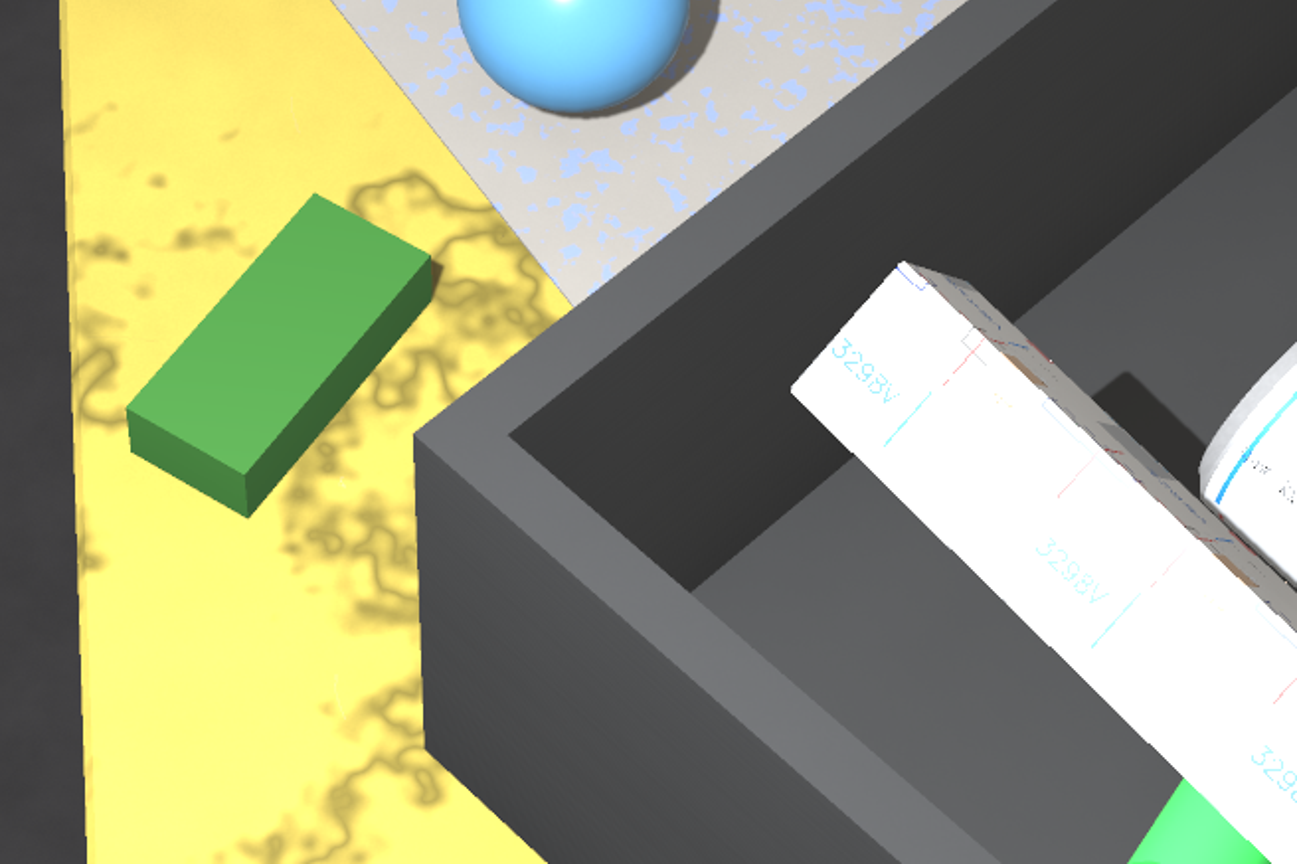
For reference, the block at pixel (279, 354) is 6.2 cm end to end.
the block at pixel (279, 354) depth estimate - 83.4 cm.
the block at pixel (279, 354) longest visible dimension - 6.2 cm.
